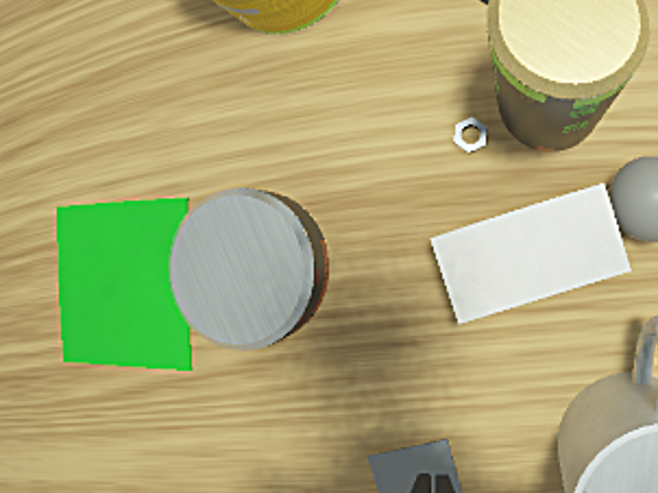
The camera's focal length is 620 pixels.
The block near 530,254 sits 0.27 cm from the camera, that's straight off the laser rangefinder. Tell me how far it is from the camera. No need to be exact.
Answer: That 0.27 cm doesn't fit this picture. I'd estimate 0.27 m.
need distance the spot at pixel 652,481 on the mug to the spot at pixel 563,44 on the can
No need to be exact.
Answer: 0.24 m.
